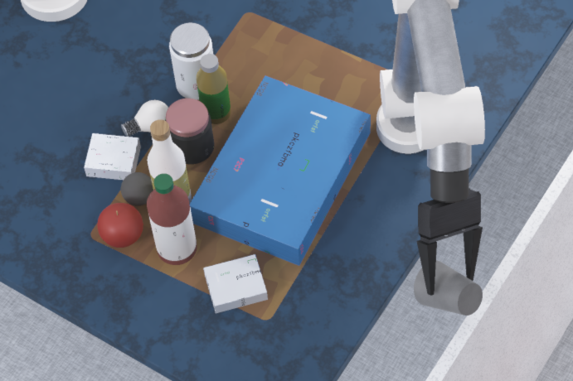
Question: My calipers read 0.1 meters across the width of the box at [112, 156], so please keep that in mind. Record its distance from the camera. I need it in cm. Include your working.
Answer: Physical size = 10.0 cm (given)
Opposite edges: (87, 154), (137, 159)
Size in the image = sqrt((137 - 87)**2 + (159 - 154)**2) = 50 px
Focal length ~ 1560 px
Depth = focal length * physical size / size in the image = 1560 * 10.0 / 50 = 312.0 cm
